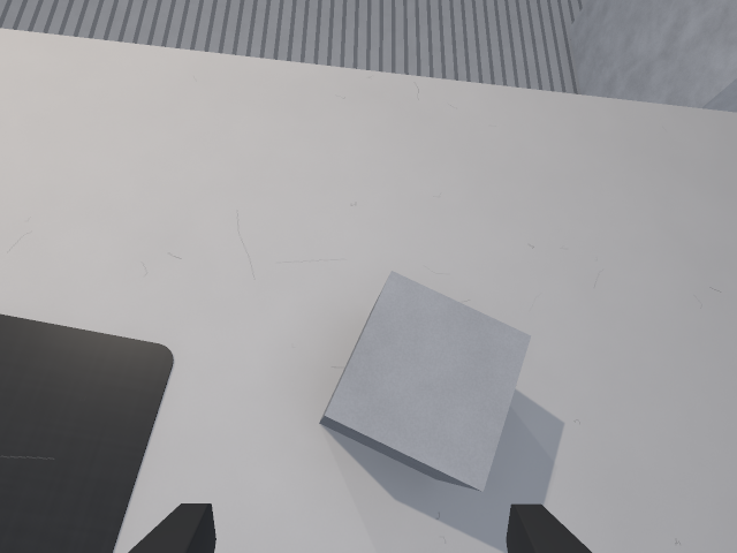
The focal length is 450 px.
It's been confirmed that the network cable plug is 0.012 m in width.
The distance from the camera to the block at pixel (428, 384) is 0.161 m.
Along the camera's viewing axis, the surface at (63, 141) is 0.238 m out.
